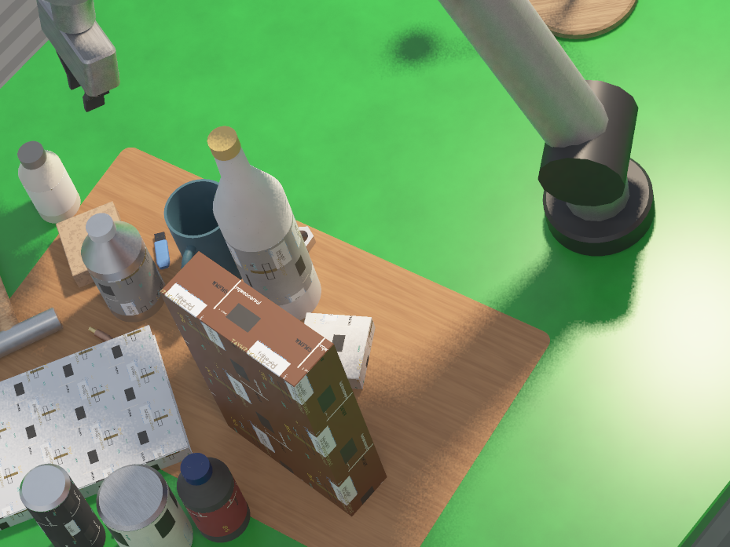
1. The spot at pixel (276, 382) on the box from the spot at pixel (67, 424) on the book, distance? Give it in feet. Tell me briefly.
1.3 feet or so.
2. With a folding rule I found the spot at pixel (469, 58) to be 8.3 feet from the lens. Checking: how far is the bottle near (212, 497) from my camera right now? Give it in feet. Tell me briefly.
7.2 feet.
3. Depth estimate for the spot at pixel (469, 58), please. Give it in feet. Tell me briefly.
Using the given value, 8.3 feet.
